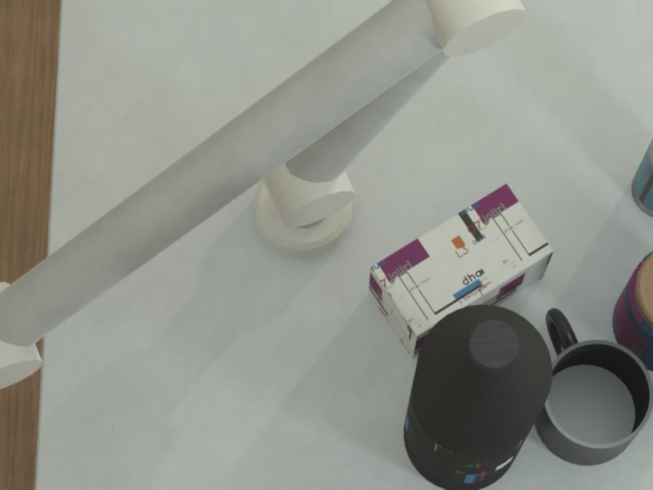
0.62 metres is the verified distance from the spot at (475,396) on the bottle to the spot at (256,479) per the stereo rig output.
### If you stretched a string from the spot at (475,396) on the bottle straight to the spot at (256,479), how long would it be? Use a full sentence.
The vector from the spot at (475,396) on the bottle to the spot at (256,479) has a length of 0.62 metres.

